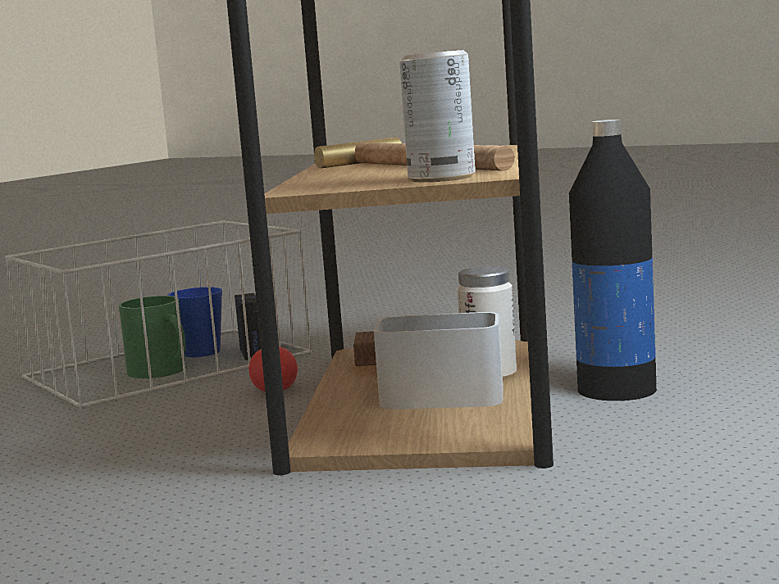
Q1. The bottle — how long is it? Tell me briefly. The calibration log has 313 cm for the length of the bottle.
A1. I think there's been a mix-up: it looks like 313mm, not 313 cm.

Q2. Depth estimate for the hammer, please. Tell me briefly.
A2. 1295mm, roughly.

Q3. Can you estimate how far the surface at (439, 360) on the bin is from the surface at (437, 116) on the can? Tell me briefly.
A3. 298mm or so.

